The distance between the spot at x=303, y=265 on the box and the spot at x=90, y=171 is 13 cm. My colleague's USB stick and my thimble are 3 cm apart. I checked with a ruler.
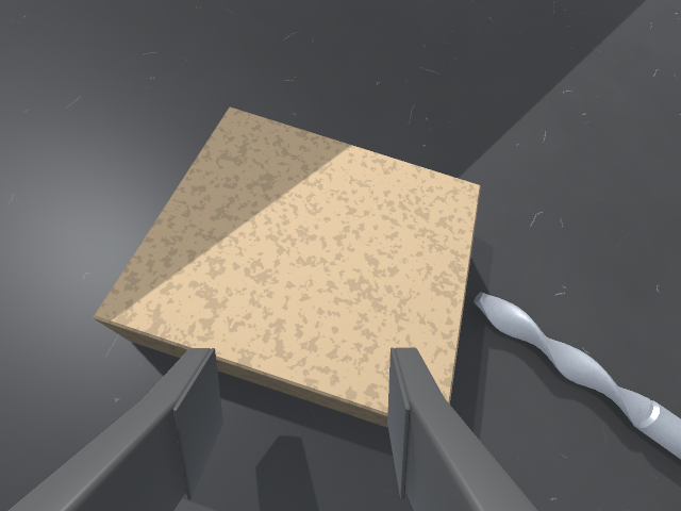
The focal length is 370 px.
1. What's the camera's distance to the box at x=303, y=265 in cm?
about 14.1 centimetres
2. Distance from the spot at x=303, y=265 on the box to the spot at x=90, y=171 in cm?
13 centimetres
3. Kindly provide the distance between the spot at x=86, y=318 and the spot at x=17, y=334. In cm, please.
about 2.5 centimetres
